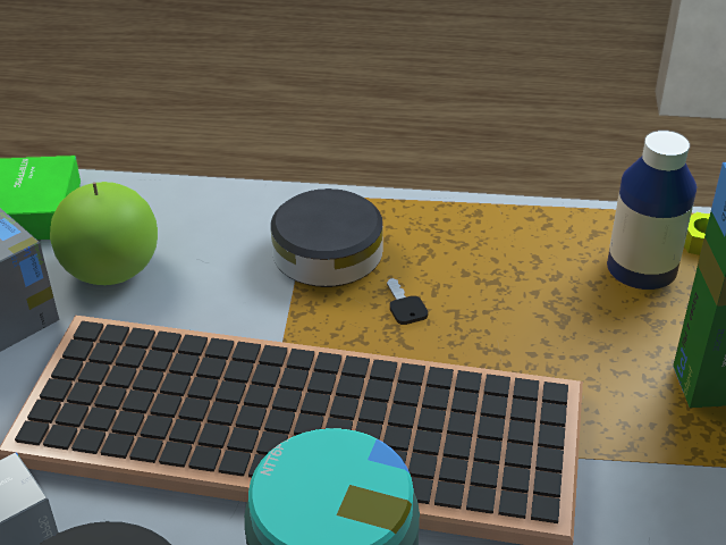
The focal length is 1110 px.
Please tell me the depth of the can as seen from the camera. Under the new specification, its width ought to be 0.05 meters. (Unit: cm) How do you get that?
True size ~ 8.3 cm
Edges: (271, 237), (382, 237)
Size in the image = 382 - 271 = 111 px
Distance = focal length * true size / size in the image = 1110 * 8.3 / 111 = 83.0 cm
